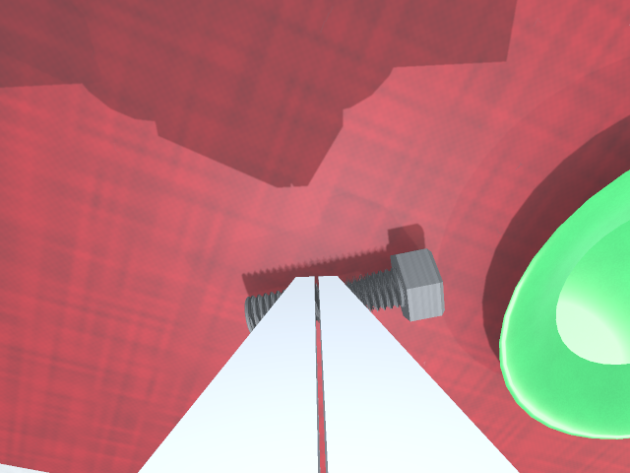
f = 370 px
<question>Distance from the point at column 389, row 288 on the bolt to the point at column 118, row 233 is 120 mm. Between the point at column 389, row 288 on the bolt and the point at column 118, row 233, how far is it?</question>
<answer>120 mm.</answer>
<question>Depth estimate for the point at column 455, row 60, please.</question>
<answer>137 mm.</answer>
